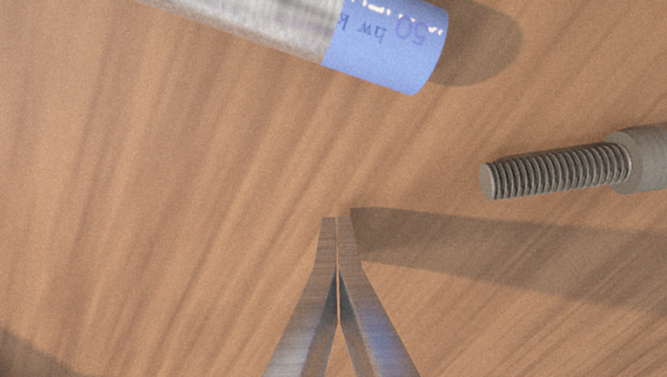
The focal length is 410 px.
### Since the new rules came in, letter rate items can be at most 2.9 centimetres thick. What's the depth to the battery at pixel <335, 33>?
~8.7 centimetres

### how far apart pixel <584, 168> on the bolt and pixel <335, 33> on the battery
~8.1 centimetres

